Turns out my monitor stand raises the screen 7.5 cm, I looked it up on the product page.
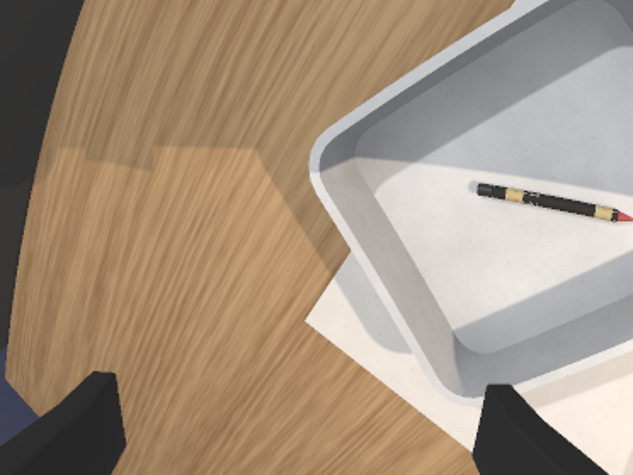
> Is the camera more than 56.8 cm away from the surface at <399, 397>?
No.
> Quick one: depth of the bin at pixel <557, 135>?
Around 32.2 cm.
